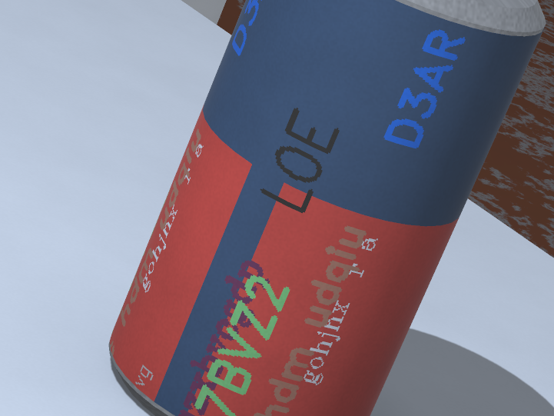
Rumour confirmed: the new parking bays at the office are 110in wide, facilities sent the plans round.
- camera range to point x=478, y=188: 130.7in
